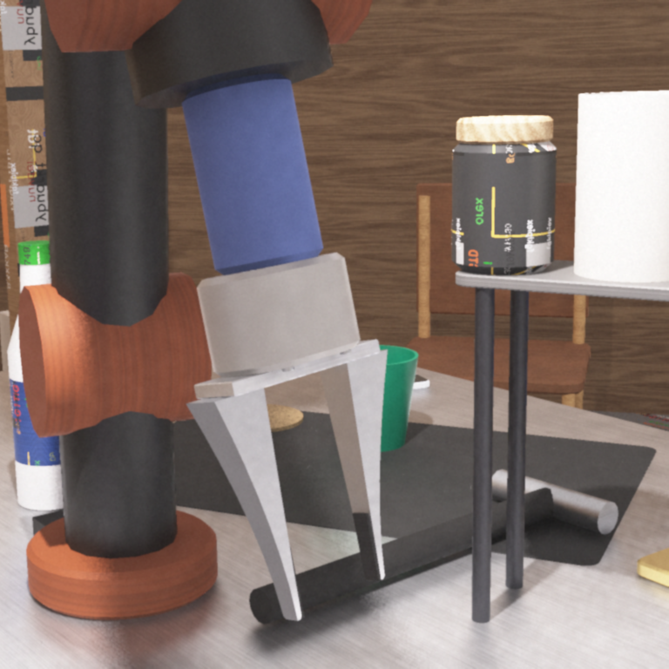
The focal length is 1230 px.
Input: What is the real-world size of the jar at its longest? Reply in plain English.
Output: The overall length of the jar works out to 9.9 cm.
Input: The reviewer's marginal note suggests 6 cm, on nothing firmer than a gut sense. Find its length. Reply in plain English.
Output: The overall length of the jar works out to 9.9 cm.
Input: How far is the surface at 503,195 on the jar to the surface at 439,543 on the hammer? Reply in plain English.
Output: Measured point to point, the surface at 503,195 on the jar and the surface at 439,543 on the hammer are 29.1 cm apart.
